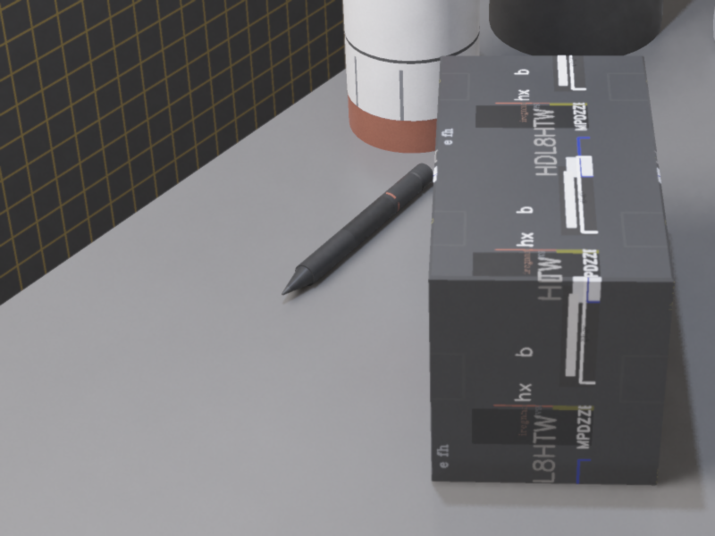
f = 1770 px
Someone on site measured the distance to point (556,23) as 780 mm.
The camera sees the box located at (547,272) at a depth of 522 mm.
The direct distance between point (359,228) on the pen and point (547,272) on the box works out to 164 mm.
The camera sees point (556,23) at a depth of 780 mm.
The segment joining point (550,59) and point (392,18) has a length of 93 mm.
